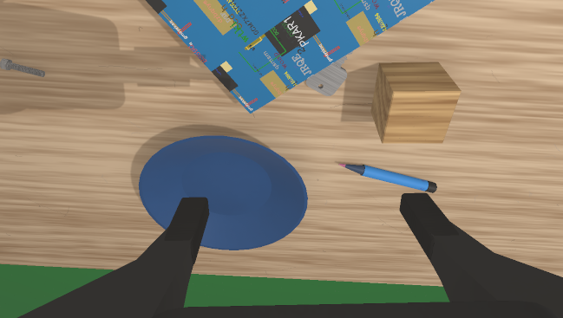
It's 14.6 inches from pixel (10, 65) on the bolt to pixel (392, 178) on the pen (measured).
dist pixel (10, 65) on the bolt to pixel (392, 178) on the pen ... 14.6 inches
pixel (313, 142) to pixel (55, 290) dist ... 112.6 inches
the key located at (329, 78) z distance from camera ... 11.6 inches
